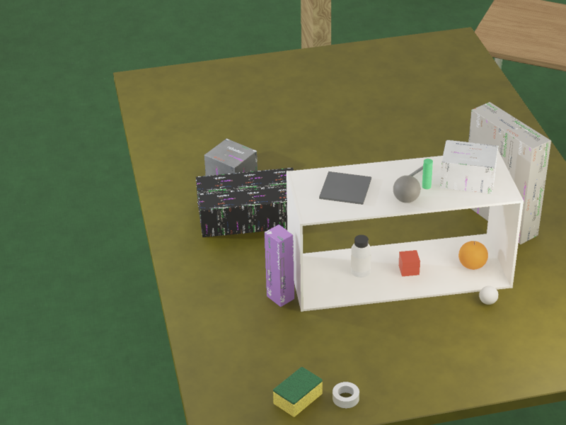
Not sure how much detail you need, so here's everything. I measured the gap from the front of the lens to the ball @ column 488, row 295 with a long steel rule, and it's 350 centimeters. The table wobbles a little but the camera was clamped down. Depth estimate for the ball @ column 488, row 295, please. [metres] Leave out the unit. 3.5
